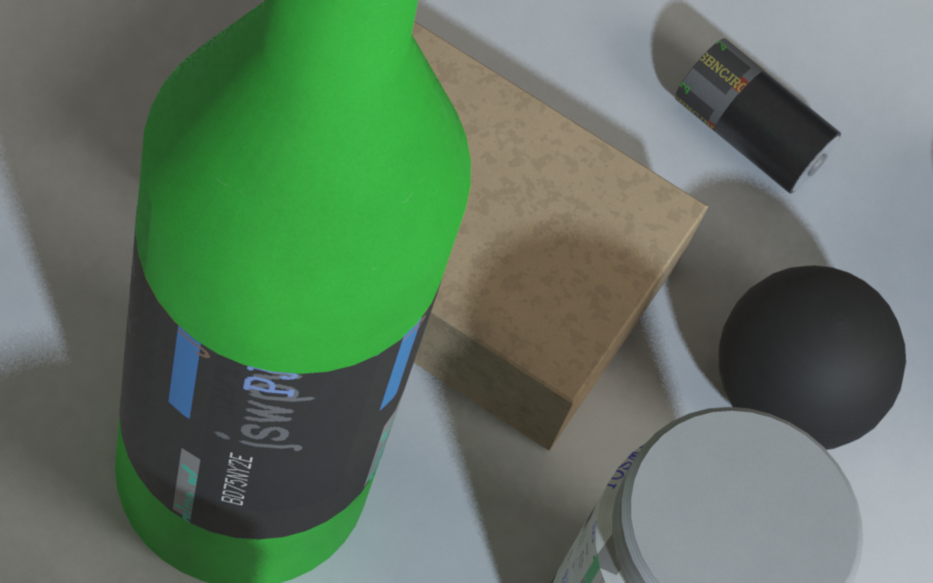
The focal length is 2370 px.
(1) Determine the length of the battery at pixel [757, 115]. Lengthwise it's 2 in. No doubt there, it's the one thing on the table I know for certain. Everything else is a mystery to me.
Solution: 2 in.
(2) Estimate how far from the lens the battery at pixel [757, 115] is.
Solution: Approx. 29.2 in.
